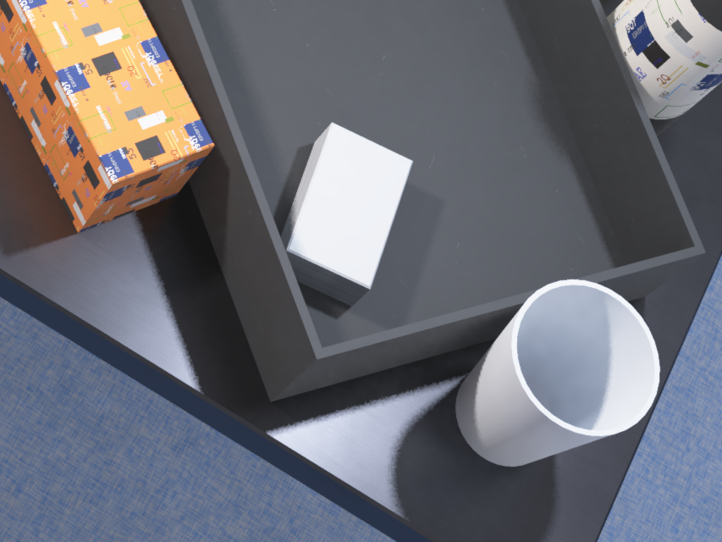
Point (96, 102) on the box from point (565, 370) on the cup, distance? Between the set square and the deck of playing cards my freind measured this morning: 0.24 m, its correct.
About 0.31 m
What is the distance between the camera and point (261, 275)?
About 1.26 m
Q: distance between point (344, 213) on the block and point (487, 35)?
About 0.19 m
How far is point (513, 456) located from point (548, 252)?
About 0.15 m
